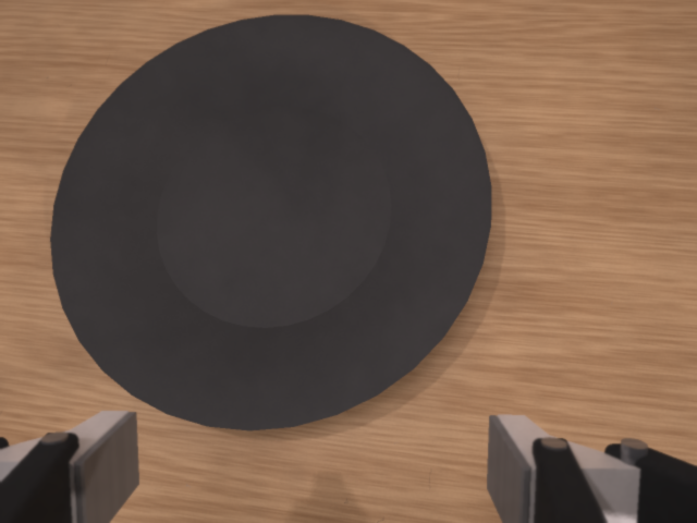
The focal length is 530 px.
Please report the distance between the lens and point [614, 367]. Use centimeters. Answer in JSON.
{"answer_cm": 19.7}
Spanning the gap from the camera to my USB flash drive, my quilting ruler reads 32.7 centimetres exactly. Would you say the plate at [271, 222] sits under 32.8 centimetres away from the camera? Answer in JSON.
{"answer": true}
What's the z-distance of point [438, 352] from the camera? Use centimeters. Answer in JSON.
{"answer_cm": 20.6}
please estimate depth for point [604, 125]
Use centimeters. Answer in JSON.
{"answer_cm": 22.7}
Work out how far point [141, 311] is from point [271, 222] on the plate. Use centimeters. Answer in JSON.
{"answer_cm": 6.4}
